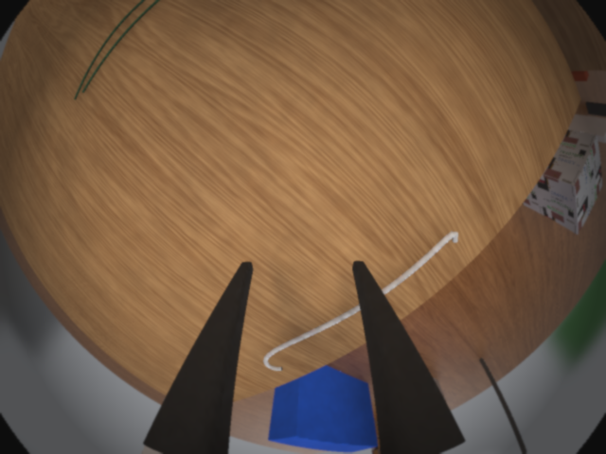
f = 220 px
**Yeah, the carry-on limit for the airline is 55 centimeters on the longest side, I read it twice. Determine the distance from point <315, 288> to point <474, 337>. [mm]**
Approximately 2049 millimetres.

